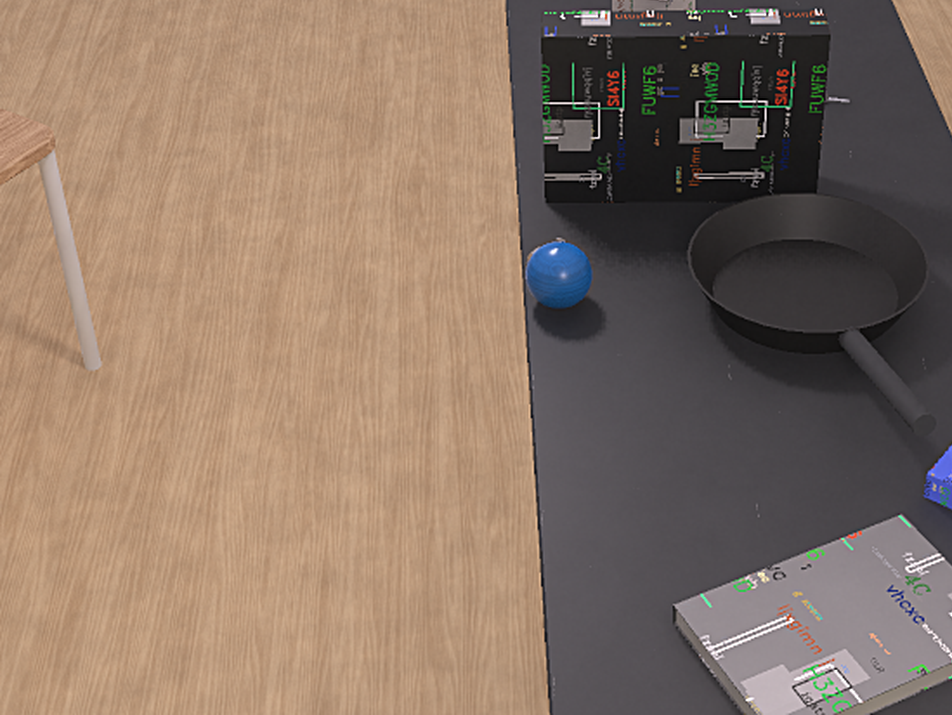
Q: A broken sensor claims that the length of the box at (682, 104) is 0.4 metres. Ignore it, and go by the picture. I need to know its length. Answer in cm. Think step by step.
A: Depth ≈ 183.6 cm
Endpoints: (544, 107), (824, 104)
Span in the image = √((824 - 544)² + (107 - 104)²) = 280 px
Focal length ≈ 1750 px
True span = depth · span in the image / focal length = 183.6 · 280 / 1750 = 29.4 cm
